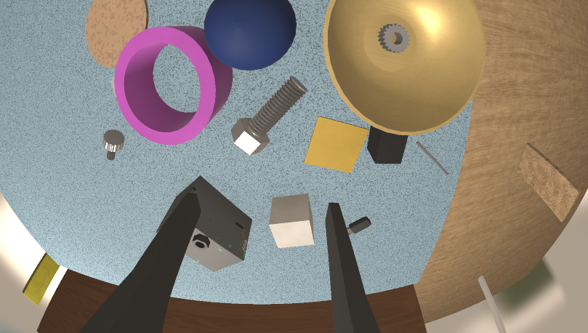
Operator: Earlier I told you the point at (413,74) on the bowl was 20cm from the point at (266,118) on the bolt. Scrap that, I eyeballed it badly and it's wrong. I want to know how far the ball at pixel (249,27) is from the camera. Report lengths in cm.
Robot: 11
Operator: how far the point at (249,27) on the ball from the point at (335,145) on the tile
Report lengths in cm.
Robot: 15
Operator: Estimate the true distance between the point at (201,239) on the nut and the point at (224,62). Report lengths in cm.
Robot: 17
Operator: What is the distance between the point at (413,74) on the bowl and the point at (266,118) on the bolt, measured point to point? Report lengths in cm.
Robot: 14
